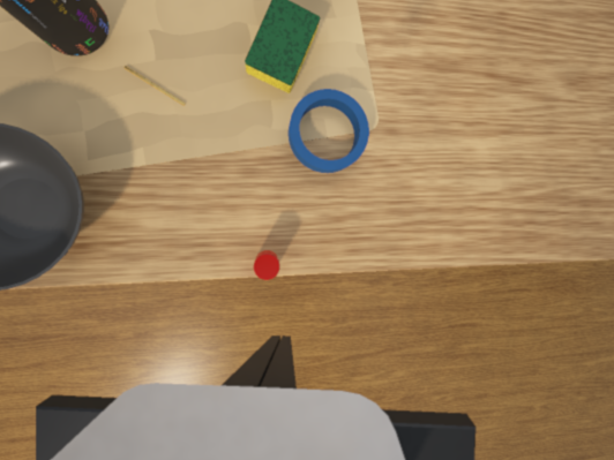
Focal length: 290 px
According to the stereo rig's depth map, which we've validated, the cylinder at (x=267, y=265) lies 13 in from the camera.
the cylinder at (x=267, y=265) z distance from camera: 13 in
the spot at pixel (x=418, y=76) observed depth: 15.4 in
